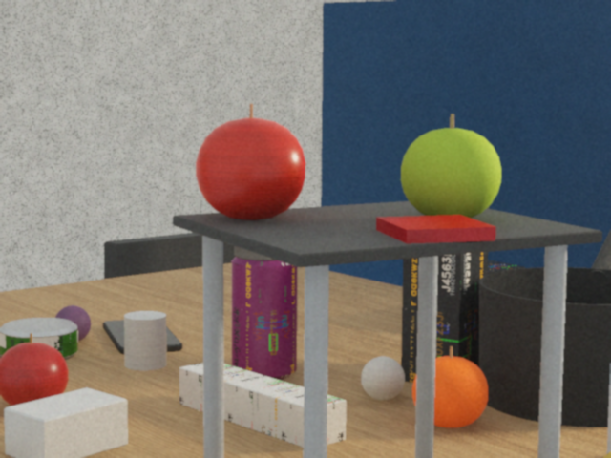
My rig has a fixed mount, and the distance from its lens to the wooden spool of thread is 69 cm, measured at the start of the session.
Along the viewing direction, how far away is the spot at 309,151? 504.9 cm
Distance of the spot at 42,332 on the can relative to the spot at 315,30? 372.7 cm
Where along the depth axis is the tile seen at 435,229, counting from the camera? 80.1 cm
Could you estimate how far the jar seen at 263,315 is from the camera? 131 cm
